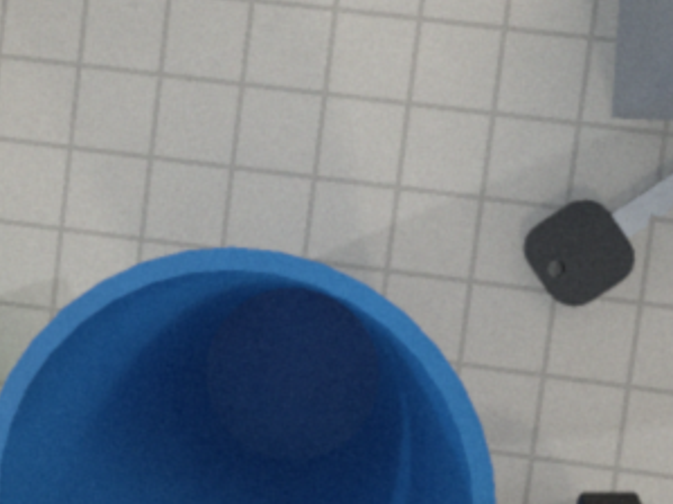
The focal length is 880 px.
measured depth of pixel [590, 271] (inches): 8.4
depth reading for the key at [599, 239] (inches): 8.4
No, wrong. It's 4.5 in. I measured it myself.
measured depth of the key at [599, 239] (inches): 4.5
